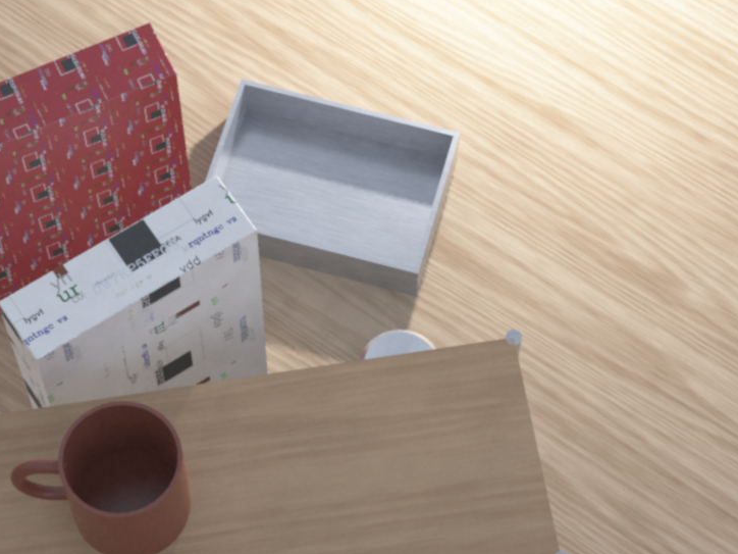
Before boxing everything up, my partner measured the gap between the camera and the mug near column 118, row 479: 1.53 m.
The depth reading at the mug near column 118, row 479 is 1.53 m.
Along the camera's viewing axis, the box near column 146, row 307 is 1.56 m out.
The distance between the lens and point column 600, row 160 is 1.93 m.
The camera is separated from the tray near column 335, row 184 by 1.92 m.
